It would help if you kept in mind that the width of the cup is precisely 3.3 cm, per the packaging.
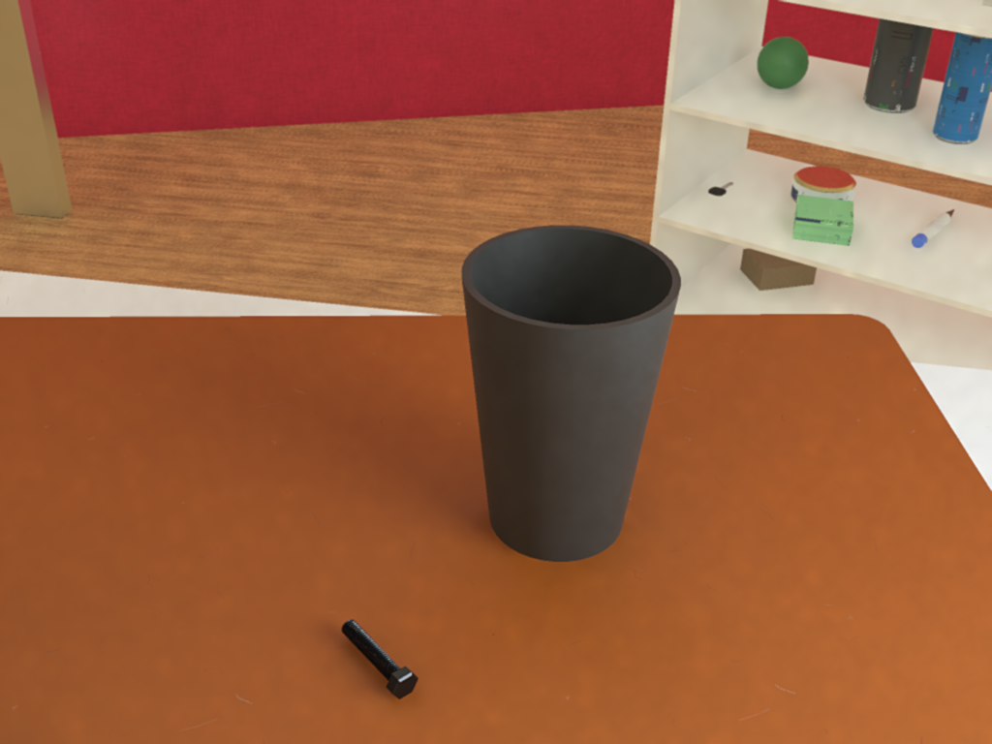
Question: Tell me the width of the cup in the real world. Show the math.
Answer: True size ≈ 3.3 cm (given)
So the width is 3.3 cm.
